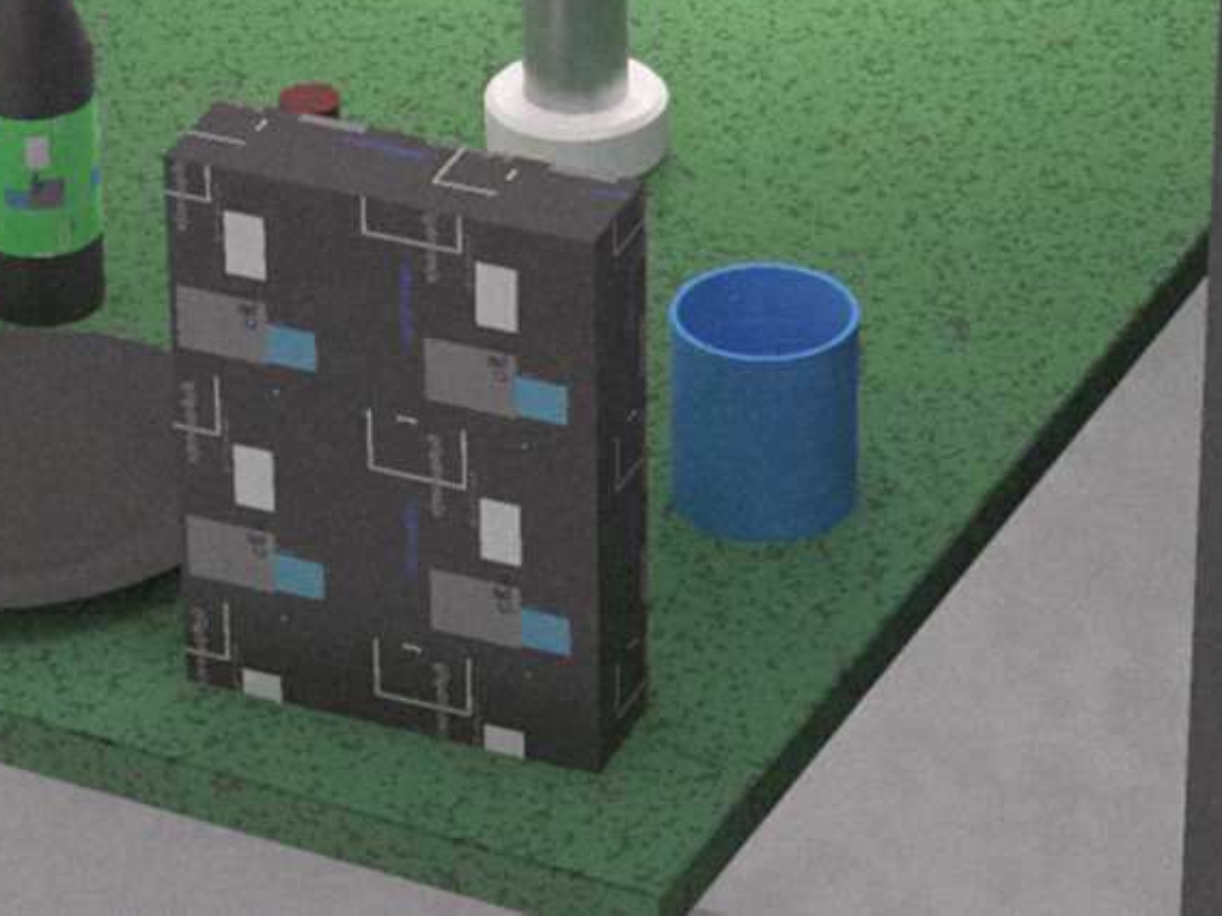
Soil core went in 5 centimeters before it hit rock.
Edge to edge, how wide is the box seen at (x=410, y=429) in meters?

0.21

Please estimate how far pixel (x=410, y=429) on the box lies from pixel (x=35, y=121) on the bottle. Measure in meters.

0.4

